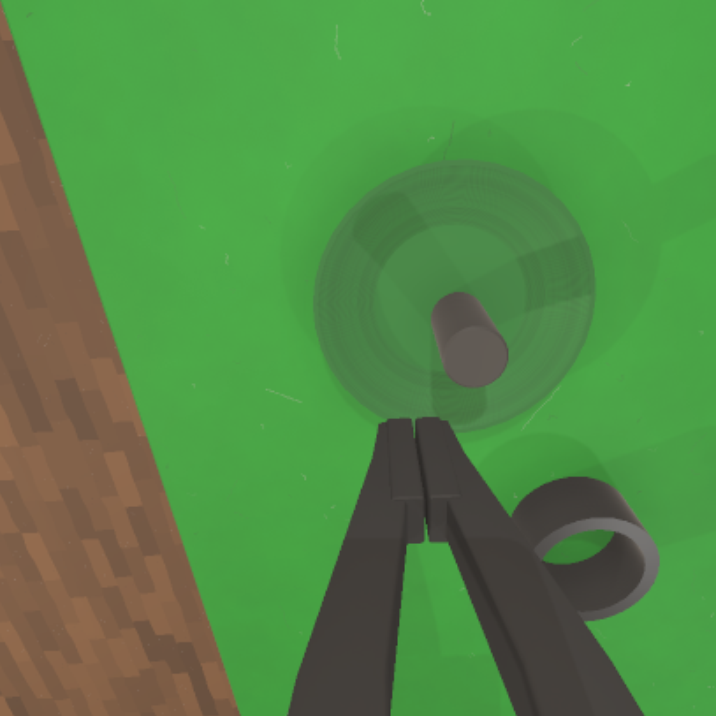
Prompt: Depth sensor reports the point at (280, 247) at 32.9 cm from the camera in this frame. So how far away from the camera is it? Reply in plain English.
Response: The depth is 32.9 cm.

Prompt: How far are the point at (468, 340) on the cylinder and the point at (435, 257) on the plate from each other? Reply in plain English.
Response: Straight line: 7.9 cm.

